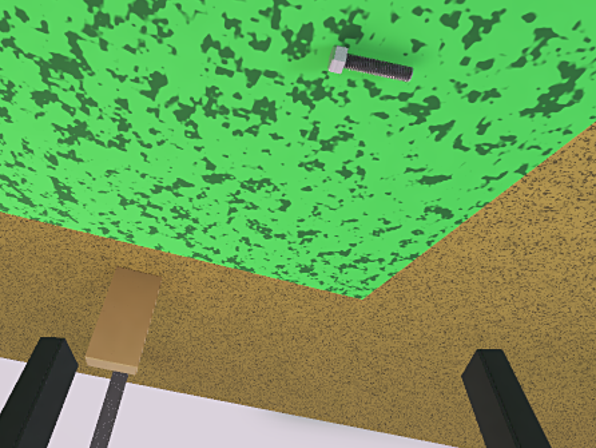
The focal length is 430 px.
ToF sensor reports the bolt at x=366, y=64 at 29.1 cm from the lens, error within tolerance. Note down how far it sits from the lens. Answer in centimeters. 29.1 centimetres.
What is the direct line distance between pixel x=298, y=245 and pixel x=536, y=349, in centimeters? I get 299.9 centimetres.
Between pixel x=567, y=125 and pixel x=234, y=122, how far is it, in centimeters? Straight line: 25.4 centimetres.
